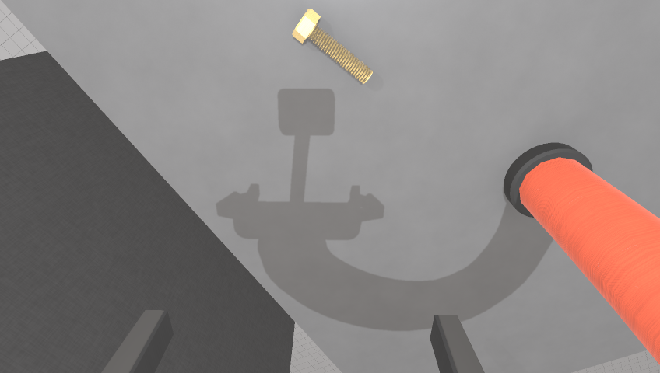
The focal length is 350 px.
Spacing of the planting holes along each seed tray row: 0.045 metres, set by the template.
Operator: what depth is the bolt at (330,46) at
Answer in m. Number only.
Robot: 0.324
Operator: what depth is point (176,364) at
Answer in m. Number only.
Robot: 0.627
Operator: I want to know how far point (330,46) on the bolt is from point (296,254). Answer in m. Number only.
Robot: 0.268
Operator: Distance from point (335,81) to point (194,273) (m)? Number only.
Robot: 0.593
